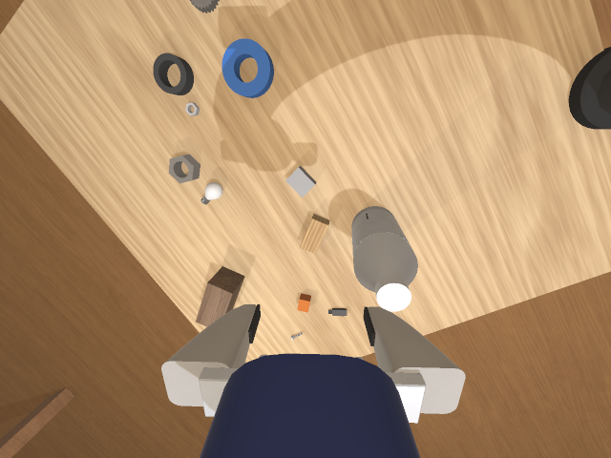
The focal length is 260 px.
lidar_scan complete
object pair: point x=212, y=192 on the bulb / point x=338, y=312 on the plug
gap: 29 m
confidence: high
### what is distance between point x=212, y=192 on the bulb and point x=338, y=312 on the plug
That 29 m doesn't fit this picture. I'd estimate 29.2 cm.

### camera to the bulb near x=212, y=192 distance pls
Maybe 39.4 cm.

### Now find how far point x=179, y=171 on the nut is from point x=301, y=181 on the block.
I get 19.6 cm.

